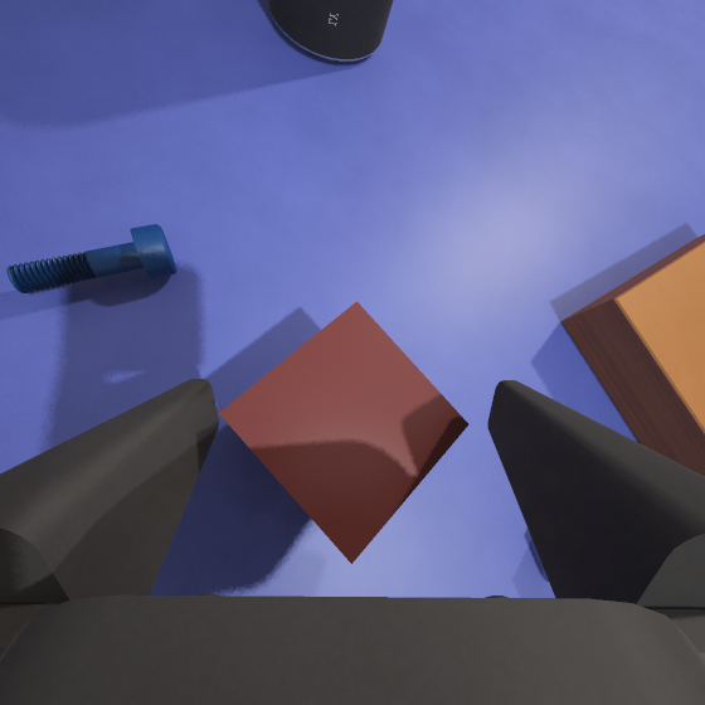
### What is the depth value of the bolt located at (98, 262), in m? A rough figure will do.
0.12

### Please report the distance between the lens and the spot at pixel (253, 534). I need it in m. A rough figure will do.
0.12

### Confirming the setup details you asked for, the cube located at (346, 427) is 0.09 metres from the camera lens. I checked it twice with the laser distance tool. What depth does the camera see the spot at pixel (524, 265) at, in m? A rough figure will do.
0.18

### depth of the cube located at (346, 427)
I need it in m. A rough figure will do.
0.09

